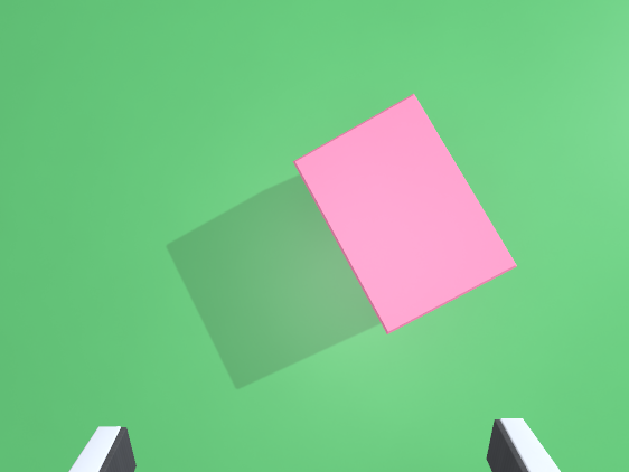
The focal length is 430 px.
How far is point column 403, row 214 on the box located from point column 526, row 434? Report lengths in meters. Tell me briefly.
approx 0.077 meters
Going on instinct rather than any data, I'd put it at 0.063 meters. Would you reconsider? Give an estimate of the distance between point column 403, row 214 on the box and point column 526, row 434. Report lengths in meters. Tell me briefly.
About 0.077 meters, straight-line.
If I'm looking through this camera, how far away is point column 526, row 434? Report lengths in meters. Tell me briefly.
Somewhere near 0.113 meters.
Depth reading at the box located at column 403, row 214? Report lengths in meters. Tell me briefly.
It's 0.153 meters away.
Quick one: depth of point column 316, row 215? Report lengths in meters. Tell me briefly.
I'd estimate 0.195 meters.
